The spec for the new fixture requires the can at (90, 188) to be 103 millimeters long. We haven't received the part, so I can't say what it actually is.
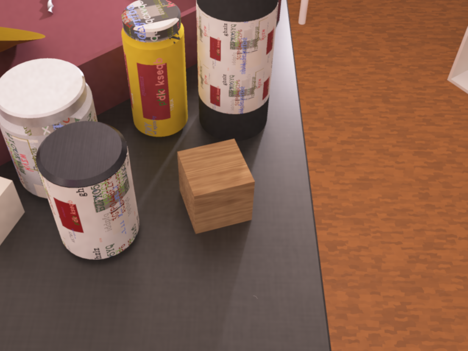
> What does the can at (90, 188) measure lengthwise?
Around 125 millimeters.
